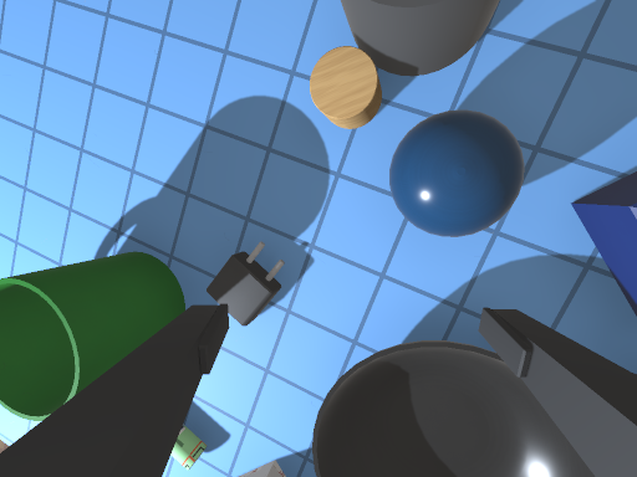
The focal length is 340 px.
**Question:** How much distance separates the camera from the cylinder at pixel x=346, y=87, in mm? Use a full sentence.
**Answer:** The depth of the cylinder at pixel x=346, y=87 is 189 mm.

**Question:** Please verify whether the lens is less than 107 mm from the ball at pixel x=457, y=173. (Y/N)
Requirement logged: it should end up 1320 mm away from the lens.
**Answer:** N.

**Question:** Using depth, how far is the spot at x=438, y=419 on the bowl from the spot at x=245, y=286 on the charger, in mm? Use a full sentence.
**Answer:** The spot at x=438, y=419 on the bowl and the spot at x=245, y=286 on the charger are 160 mm apart.

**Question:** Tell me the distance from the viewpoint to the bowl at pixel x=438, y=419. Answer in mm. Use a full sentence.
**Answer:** Measured from the camera, the bowl at pixel x=438, y=419 is 228 mm away.

